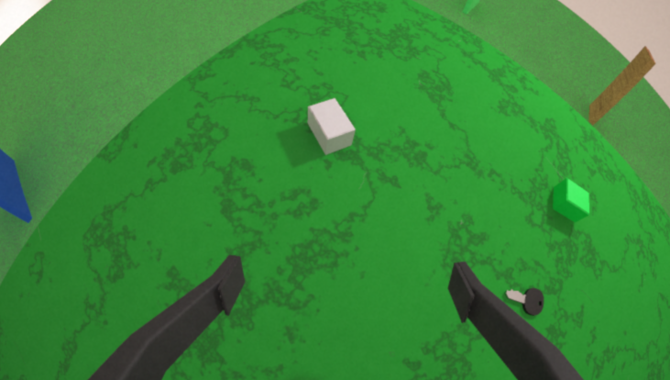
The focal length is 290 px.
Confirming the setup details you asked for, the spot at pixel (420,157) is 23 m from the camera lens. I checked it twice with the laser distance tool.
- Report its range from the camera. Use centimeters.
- That 23 m doesn't fit this picture. I'd estimate 23 centimeters.
